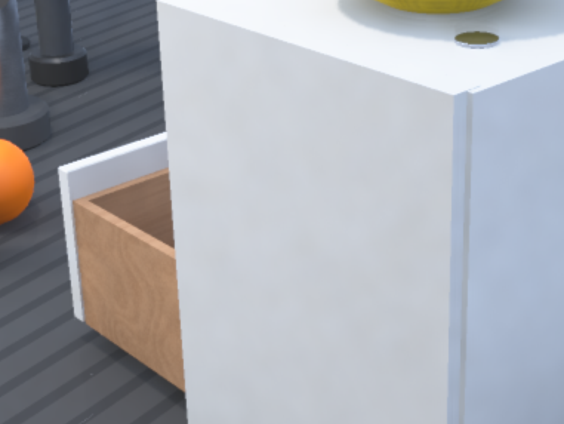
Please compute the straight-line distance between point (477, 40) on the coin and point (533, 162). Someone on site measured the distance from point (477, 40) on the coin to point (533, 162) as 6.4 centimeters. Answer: 6.4 centimeters.
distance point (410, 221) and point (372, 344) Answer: 8.1 centimeters.
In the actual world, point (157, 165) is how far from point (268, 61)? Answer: 32.6 centimeters.
